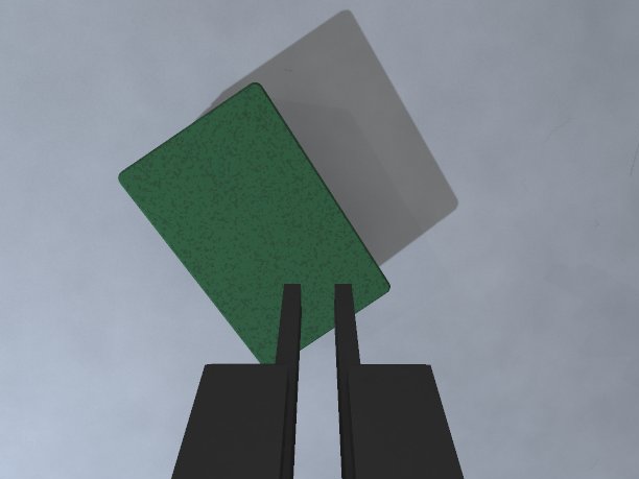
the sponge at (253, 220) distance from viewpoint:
0.162 metres.
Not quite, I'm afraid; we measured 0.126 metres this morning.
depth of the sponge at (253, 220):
0.126 metres.
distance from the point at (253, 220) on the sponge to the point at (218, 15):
0.074 metres.
